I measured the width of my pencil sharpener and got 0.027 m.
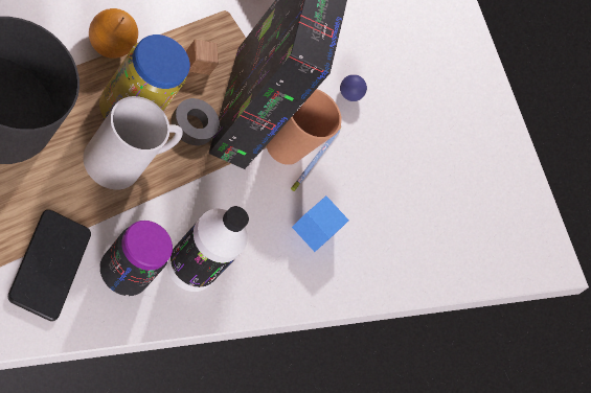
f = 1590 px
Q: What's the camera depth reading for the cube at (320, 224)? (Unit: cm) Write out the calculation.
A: True size ≈ 6.3 cm
Edge pixels: (303, 238), (337, 207)
Size in the image = √((337 - 303)² + (238 - 207)²) = 46 px
Depth = focal length × true size / size in the image = 1590 × 6.3 / 46 = 217.8 cm
